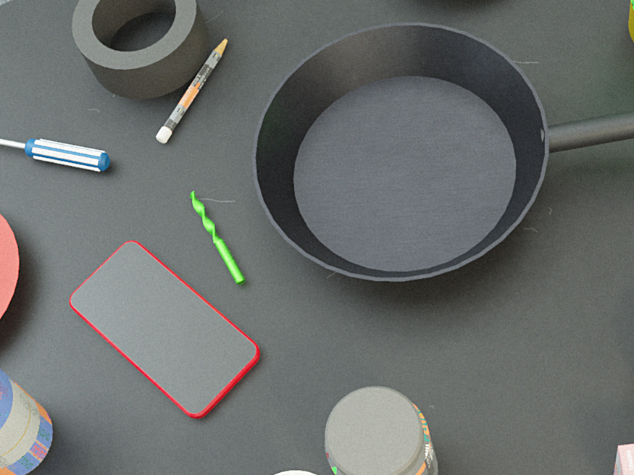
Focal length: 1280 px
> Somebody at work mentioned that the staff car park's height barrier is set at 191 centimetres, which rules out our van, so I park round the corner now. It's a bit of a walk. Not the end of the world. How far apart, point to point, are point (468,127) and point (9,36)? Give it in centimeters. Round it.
about 44 centimetres
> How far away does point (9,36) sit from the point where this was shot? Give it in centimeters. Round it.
about 120 centimetres
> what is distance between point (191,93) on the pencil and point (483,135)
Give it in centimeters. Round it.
about 26 centimetres
